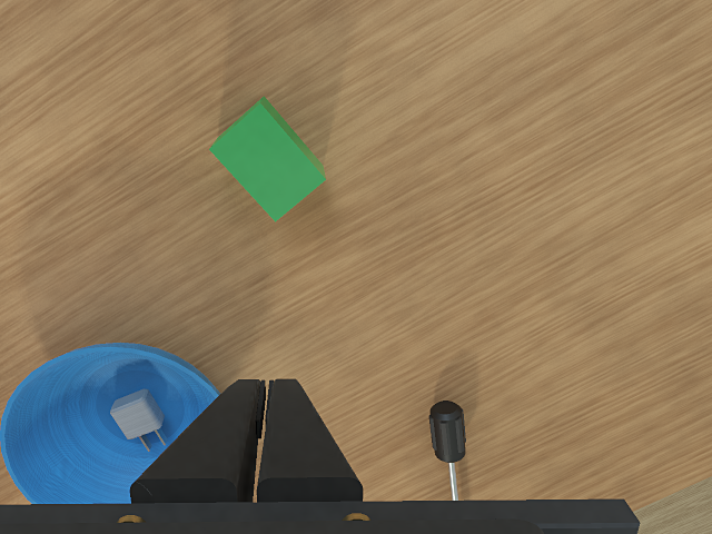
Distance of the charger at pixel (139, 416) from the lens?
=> 405 mm.
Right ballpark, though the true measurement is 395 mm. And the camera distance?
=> 395 mm.
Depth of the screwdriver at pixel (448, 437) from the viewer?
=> 419 mm.
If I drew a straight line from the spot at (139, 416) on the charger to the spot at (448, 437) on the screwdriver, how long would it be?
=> 211 mm.
